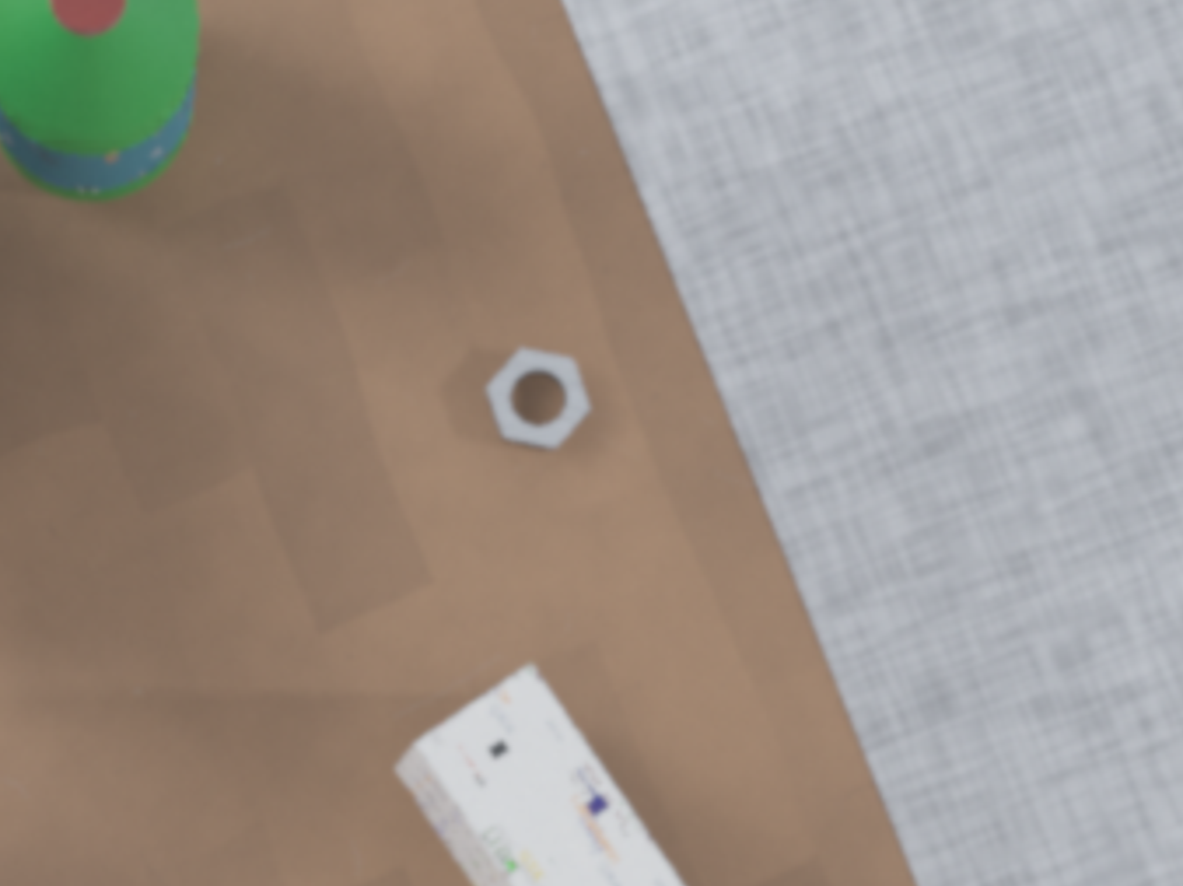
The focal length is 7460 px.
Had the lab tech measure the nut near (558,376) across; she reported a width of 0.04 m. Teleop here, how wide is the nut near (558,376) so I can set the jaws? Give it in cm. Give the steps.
True size ≈ 4.0 cm (as stated)
So the width is 4.0 cm.
